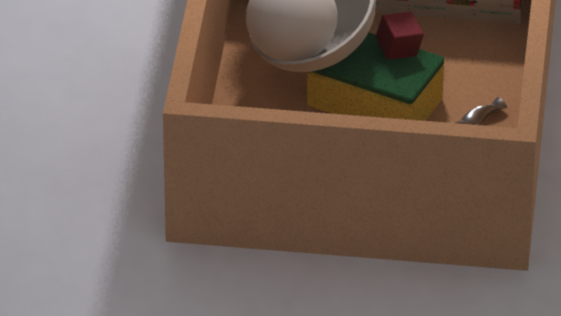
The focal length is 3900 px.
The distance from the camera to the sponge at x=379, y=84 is 2.86 meters.
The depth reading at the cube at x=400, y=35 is 2.86 meters.
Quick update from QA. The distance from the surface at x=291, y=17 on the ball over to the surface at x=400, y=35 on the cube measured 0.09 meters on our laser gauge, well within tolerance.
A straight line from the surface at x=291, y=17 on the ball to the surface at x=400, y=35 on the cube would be 0.09 meters long.
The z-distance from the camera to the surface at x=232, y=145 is 2.72 meters.
